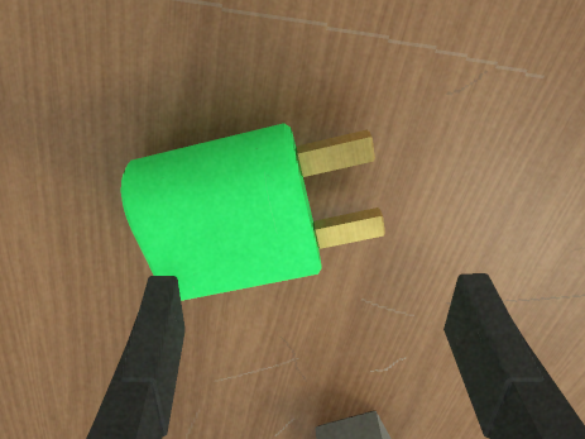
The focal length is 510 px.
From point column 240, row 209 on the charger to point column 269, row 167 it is 0.012 metres.
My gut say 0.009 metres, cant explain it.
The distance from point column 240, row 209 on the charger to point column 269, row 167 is 0.012 metres.
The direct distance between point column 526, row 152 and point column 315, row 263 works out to 0.062 metres.
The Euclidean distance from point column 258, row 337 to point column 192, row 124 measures 0.078 metres.
